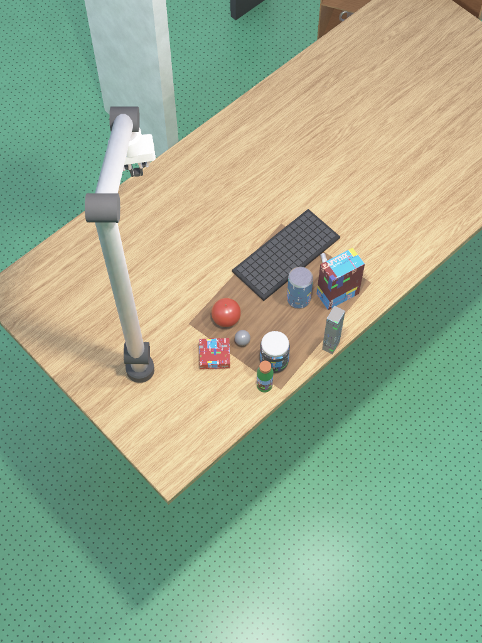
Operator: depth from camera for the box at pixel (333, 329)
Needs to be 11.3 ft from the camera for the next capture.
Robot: 8.7 ft
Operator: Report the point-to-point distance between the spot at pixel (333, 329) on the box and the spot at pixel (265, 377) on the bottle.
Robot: 0.7 ft
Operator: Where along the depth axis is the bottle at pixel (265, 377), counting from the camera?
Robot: 8.7 ft
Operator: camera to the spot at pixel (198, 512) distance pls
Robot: 11.3 ft
